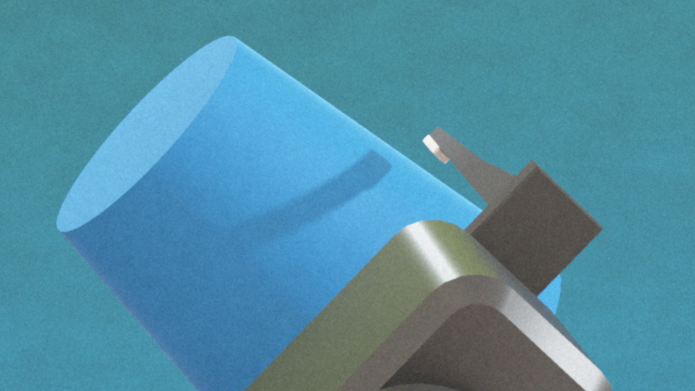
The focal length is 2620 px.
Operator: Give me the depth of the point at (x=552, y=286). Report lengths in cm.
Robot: ~64 centimetres
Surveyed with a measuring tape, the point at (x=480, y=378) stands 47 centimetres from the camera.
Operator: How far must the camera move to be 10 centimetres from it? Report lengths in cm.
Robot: 37 centimetres
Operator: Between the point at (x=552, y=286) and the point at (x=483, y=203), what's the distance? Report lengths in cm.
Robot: ~184 centimetres
